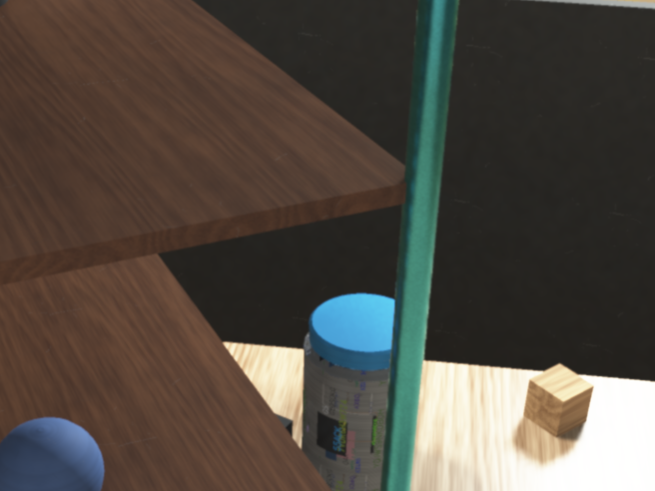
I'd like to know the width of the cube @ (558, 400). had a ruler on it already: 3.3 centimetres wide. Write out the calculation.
True size = 3.3 cm (given)
There's nothing to calculate: the width is 3.3 cm.
